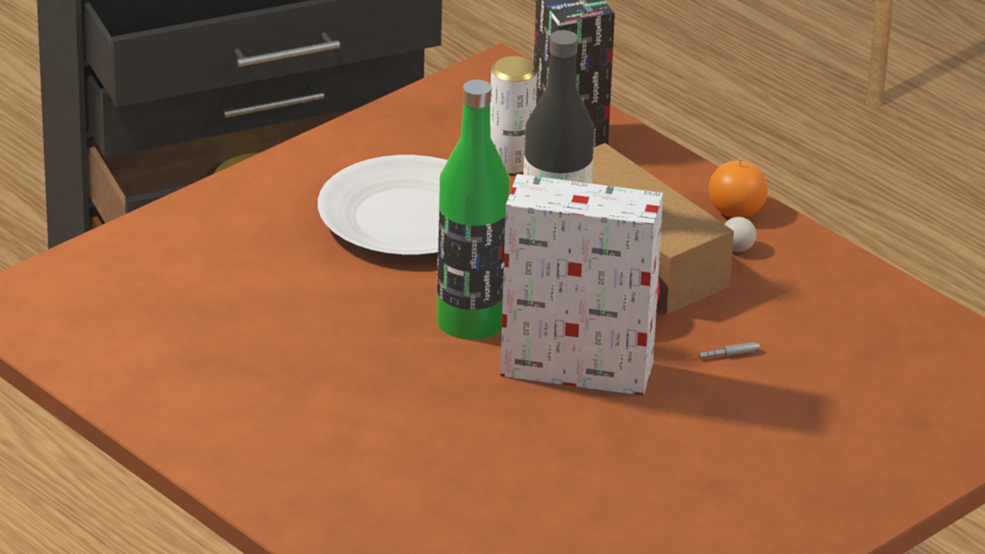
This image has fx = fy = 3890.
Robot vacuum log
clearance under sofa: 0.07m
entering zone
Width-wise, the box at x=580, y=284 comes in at 0.16m.
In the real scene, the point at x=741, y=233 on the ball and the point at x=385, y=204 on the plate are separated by 0.41m, point to point.
